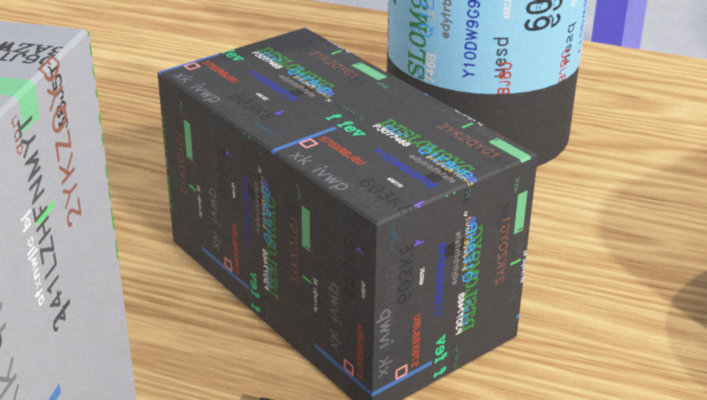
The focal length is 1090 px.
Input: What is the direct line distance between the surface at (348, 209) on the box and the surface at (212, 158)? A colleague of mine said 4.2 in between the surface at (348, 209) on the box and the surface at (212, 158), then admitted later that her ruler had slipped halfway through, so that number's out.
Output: ~3.1 in
